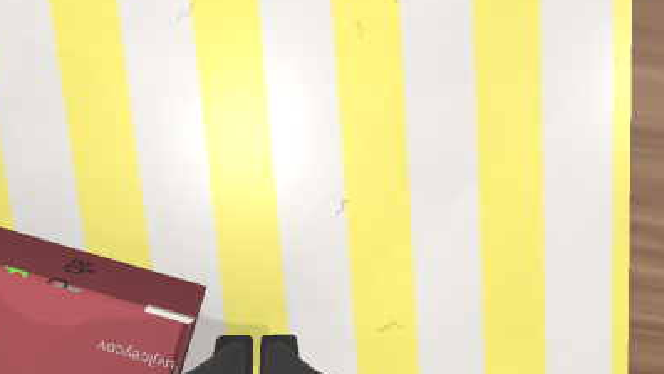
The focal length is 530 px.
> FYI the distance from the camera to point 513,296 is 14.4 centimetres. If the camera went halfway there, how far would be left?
That would be 7.2 centimetres.
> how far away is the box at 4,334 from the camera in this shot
The range from the camera to the box at 4,334 is 10.8 centimetres.
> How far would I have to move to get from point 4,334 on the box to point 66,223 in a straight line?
The distance from point 4,334 on the box to point 66,223 is 3.1 centimetres.
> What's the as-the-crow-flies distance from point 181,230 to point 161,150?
A straight line from point 181,230 to point 161,150 would be 2.1 centimetres long.
